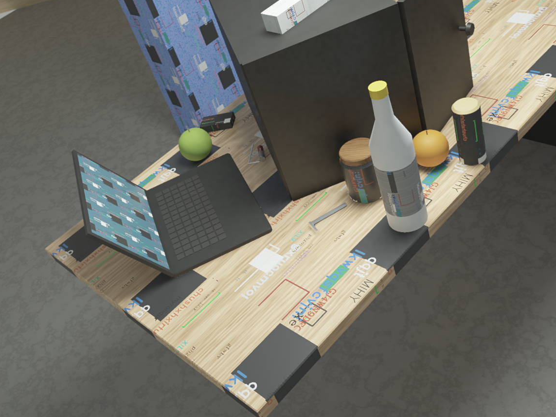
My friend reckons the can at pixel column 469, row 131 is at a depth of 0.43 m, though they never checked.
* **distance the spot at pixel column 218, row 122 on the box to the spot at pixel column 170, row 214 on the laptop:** 0.34 m
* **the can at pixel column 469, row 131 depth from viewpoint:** 1.27 m
